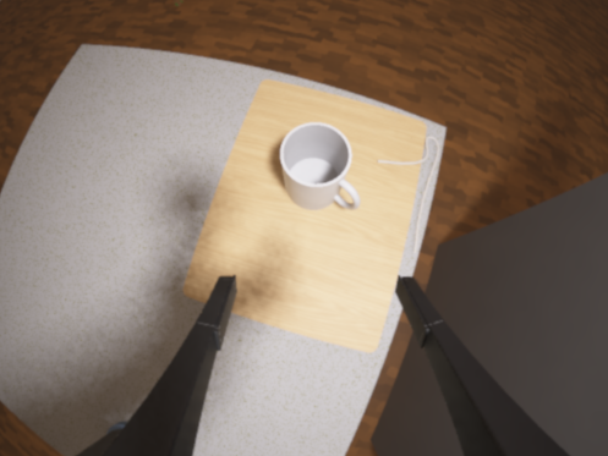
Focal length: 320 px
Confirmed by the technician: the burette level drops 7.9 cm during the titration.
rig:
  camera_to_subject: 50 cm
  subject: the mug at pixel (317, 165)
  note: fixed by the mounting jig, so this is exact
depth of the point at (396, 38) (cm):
151.7
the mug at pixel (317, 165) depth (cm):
50
